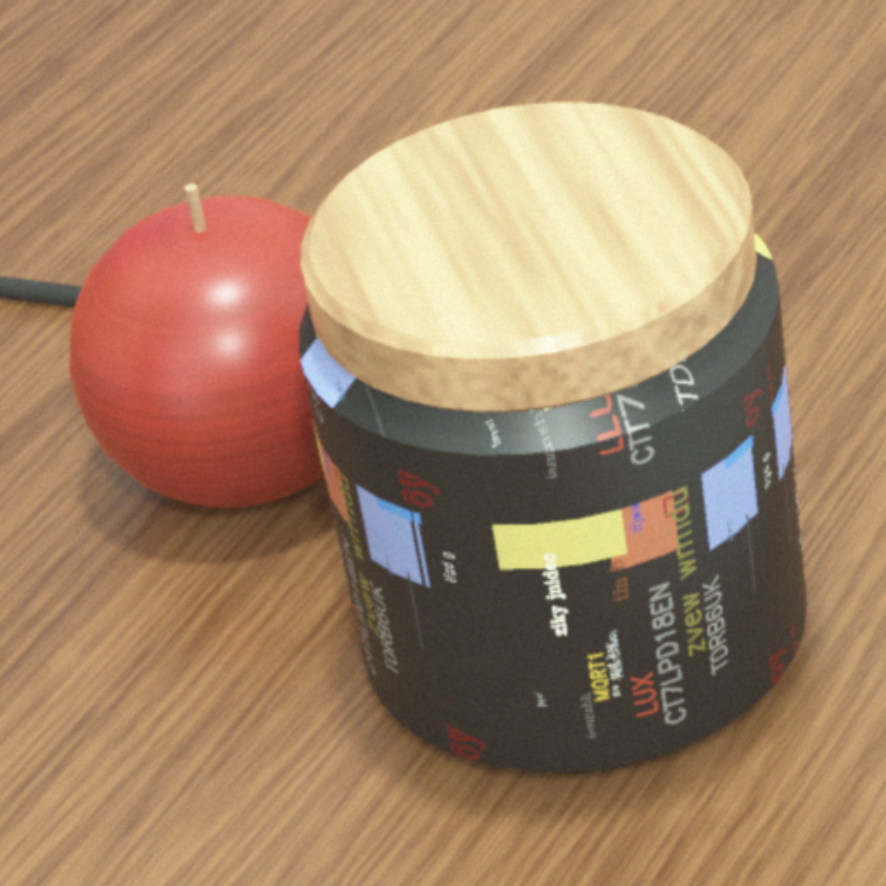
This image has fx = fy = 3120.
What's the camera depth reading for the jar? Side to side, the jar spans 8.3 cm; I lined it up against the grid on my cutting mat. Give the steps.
Actual span ≈ 8.3 cm (from the question)
Opposite edges: (327, 484), (788, 392)
Span in pixels = sqrt((788 - 327)^2 + (484 - 392)^2) = 470 px
Depth = focal length * actual span / span in pixels = 3120 * 8.3 / 470 = 55.1 cm
